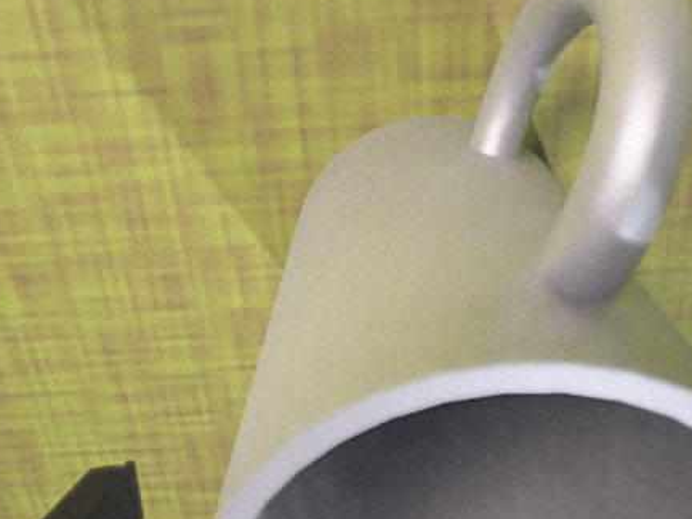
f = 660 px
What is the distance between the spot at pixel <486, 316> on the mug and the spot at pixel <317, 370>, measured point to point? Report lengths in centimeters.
Around 1.9 cm.
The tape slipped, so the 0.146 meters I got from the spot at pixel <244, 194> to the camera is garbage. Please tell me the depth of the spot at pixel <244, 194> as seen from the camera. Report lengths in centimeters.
Around 15.9 cm.
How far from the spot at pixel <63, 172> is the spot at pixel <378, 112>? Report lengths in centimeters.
Around 7.5 cm.
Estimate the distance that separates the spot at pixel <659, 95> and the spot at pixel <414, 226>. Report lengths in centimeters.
Around 3.7 cm.
